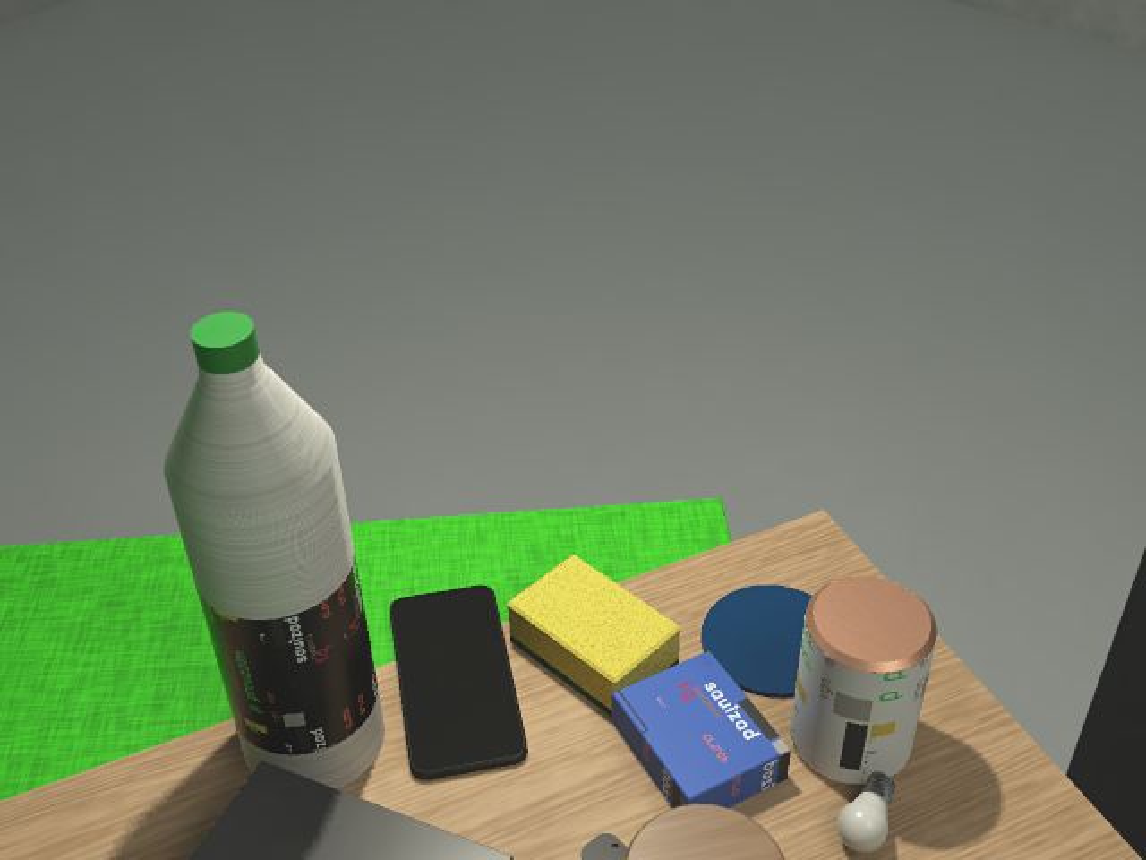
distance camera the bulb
It's about 0.751 meters away.
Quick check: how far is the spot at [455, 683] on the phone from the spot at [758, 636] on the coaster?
Approximately 0.203 meters.
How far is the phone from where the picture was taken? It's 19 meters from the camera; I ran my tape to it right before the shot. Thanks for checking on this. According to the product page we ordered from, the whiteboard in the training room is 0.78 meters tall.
It looks closer to 0.856 meters, so I'd double-check that 19 meters.
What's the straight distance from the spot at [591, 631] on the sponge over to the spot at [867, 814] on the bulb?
About 0.203 meters, straight-line.
